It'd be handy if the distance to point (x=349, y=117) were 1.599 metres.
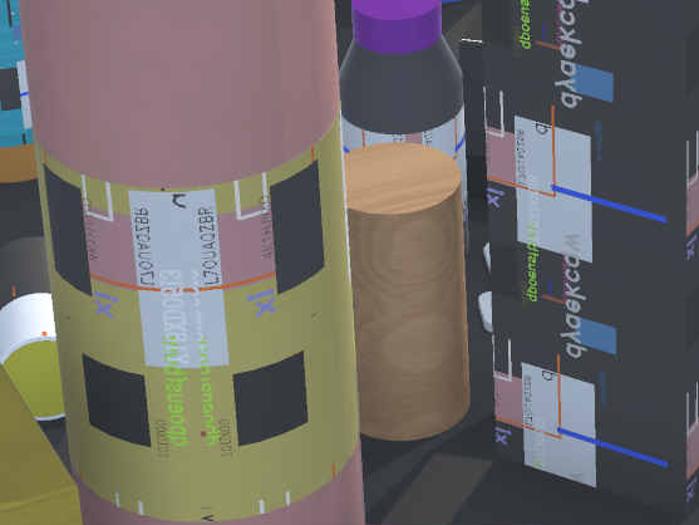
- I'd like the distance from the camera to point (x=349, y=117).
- About 1.182 metres.
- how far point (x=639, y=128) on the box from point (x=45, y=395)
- About 0.235 metres.
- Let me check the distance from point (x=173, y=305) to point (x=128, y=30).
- About 0.088 metres.
